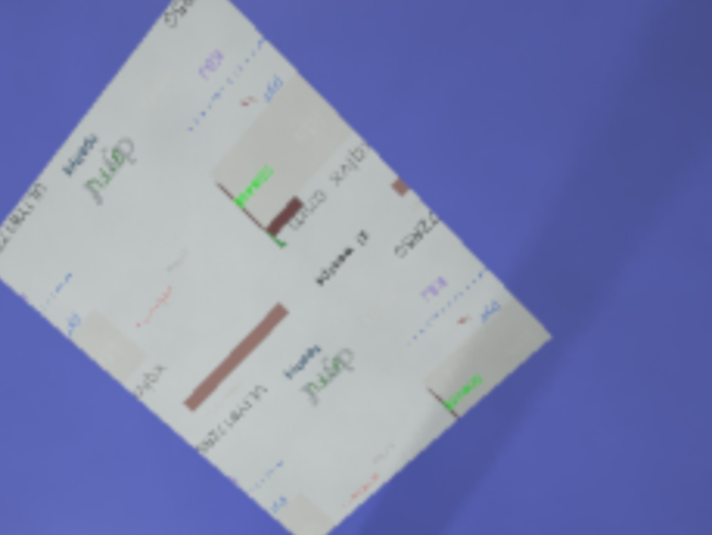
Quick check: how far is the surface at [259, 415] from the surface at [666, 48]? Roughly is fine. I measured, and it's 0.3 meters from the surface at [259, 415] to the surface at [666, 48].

0.3 meters

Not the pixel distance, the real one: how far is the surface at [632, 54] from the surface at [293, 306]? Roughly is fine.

0.22 meters

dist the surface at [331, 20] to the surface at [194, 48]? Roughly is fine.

0.08 meters

